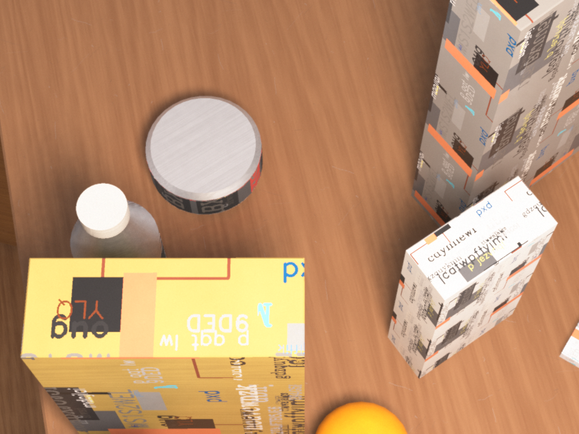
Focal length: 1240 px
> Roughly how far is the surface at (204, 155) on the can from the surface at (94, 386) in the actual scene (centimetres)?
22.9
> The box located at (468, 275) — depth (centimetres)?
71.7
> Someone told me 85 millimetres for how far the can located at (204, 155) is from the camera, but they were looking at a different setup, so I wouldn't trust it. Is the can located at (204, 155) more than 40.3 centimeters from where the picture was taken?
yep
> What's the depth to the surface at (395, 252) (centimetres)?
91.1
